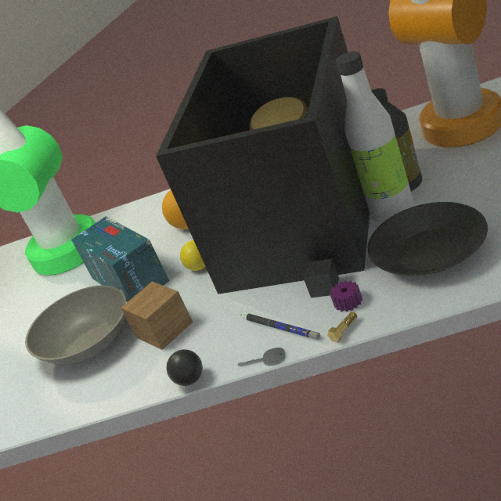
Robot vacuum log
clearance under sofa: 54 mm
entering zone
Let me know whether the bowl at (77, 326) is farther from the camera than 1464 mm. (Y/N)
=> N
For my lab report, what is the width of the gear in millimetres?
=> 34 mm
